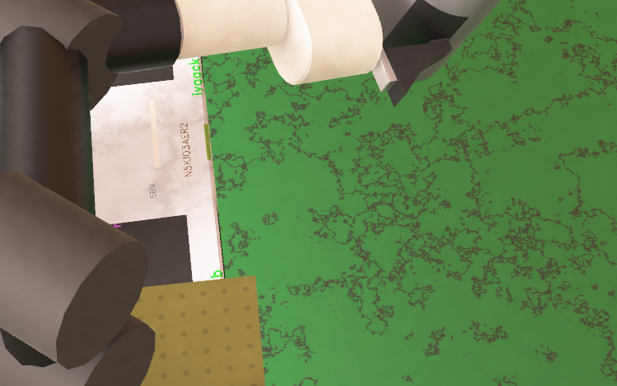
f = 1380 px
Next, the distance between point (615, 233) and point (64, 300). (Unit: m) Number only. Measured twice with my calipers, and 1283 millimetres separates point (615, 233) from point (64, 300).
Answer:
1.283
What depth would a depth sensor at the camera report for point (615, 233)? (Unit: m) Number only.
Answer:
1.75
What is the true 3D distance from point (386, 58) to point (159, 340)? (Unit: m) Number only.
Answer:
0.227
